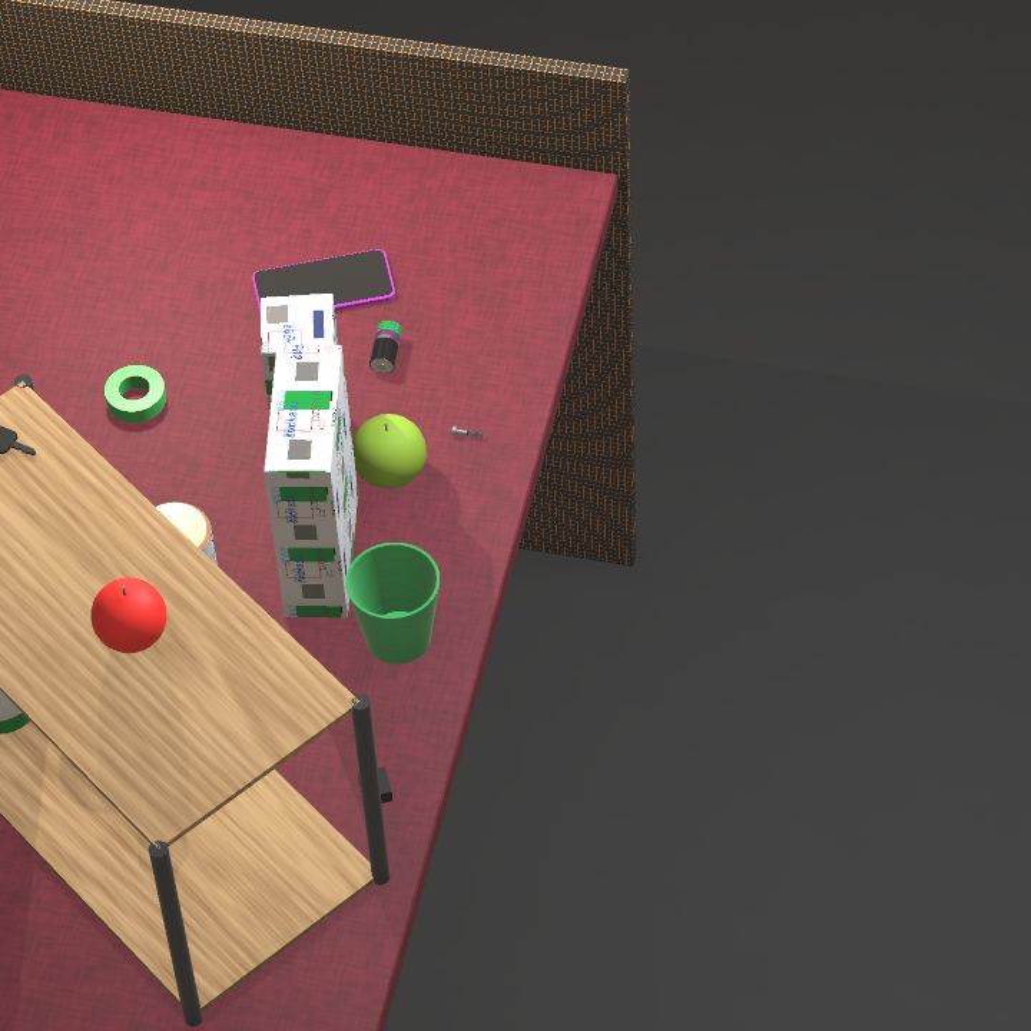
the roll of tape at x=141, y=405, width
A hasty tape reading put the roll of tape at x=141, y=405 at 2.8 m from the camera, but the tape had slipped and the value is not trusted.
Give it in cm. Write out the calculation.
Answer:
Depth ≈ 378.7 cm
Edge pixels: (106, 399), (163, 388)
Size in pixels = √((163 - 106)² + (399 - 388)²) = 58 px
Focal length ≈ 3740 px
Physical size = depth × size in pixels / focal length = 378.7 × 58 / 3740 = 5.9 cm
